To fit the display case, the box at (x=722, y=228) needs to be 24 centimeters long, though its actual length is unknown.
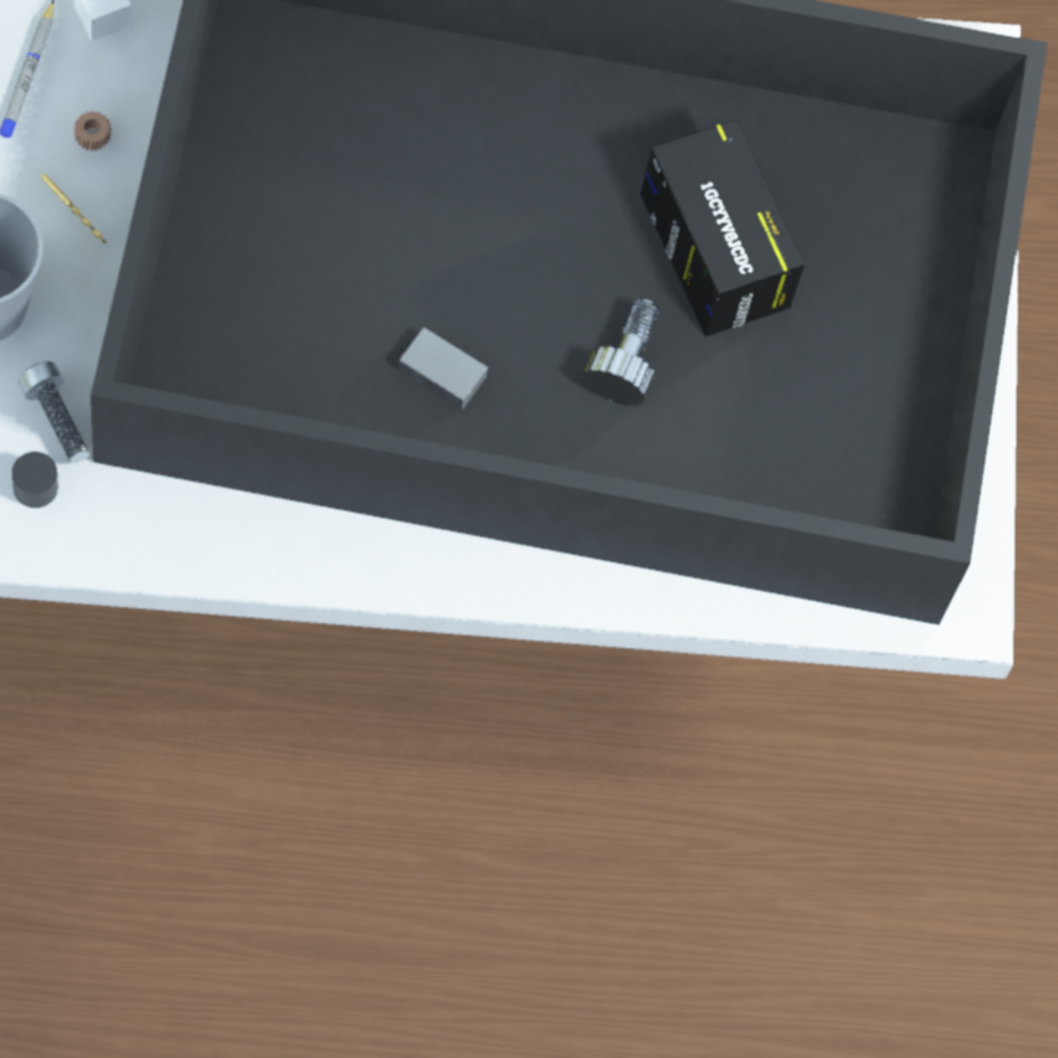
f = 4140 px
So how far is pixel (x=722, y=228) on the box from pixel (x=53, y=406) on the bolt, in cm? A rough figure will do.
48 centimeters
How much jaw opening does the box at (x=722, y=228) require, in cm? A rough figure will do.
8 centimeters
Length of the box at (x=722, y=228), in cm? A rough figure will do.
14 centimeters
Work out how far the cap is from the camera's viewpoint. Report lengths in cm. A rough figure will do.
289 centimeters
